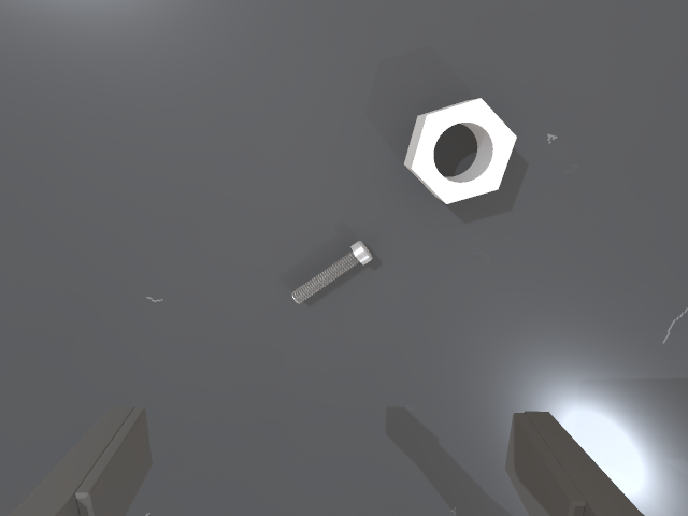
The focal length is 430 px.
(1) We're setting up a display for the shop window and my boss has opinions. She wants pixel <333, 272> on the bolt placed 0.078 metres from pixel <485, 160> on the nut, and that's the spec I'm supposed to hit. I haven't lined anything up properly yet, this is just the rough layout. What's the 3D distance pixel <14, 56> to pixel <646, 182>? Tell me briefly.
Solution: About 0.246 metres, straight-line.
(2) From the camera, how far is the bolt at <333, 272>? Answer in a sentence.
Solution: The camera is 0.176 metres from the bolt at <333, 272>.
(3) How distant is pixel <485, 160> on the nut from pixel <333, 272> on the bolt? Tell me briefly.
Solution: Approximately 0.07 metres.
